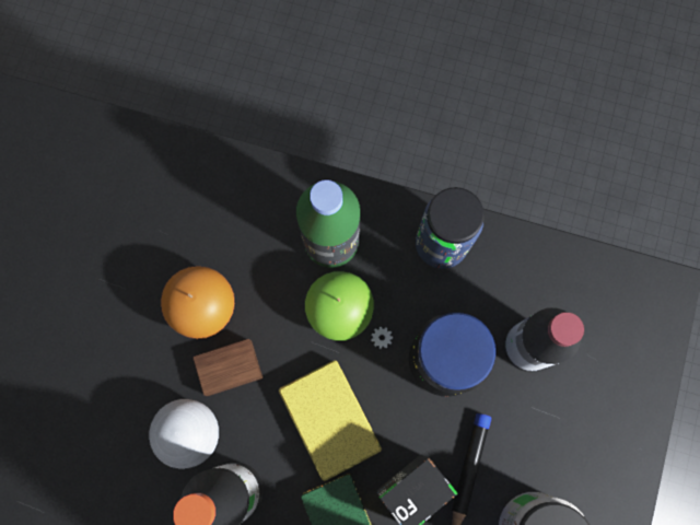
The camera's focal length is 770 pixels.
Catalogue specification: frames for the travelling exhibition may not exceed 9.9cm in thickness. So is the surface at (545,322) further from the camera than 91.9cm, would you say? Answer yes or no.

no

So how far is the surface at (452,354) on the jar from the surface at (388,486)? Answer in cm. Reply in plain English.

Approximately 15.2cm.

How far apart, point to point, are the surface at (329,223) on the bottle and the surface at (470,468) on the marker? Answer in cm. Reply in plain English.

30.8cm

